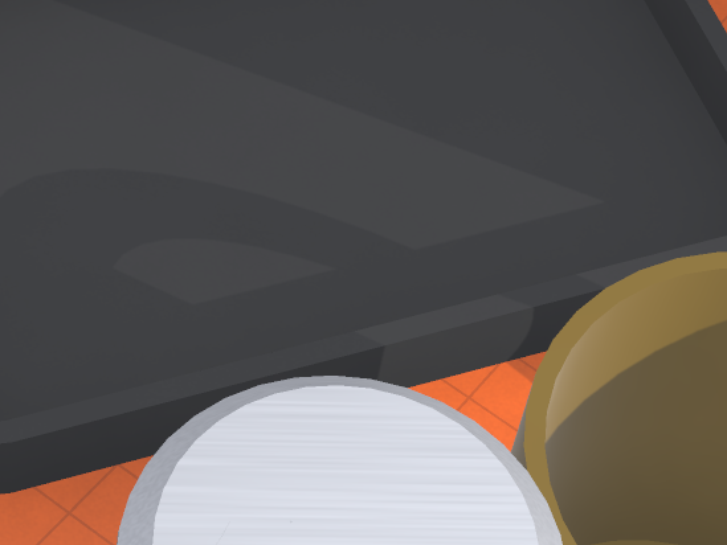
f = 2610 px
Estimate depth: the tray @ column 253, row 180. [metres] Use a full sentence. The camera is separated from the tray @ column 253, row 180 by 0.495 meters.
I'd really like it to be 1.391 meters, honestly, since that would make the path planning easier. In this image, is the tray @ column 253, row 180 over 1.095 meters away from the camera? No
